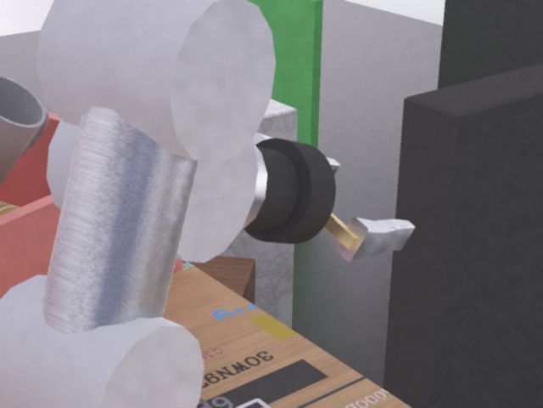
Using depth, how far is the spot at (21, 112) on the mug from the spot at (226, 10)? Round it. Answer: 42 centimetres
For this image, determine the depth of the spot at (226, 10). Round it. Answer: 50 centimetres
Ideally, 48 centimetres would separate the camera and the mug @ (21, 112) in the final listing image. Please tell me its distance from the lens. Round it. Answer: 87 centimetres
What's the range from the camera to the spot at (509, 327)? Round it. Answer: 156 centimetres
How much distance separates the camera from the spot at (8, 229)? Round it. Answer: 71 centimetres
